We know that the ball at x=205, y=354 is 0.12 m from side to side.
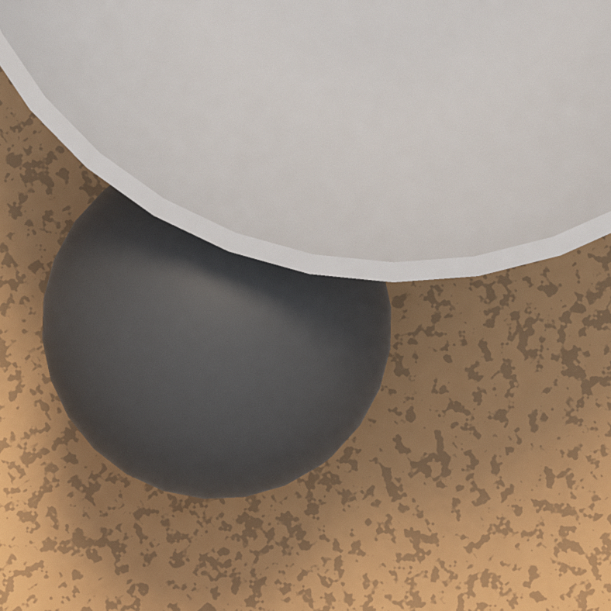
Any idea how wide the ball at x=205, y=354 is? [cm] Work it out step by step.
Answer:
True size = 12.0 cm (given)
Answer: 12.0 cm
